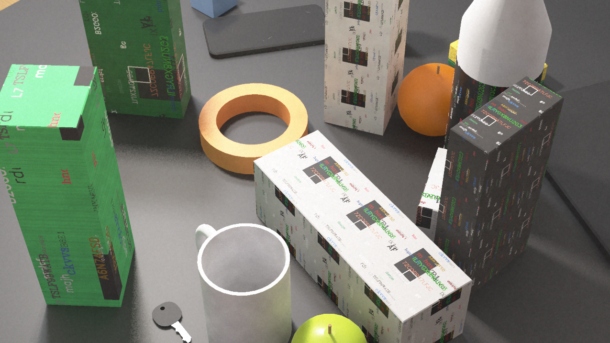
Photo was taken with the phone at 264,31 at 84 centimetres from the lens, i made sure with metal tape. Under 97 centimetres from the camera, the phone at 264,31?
yes
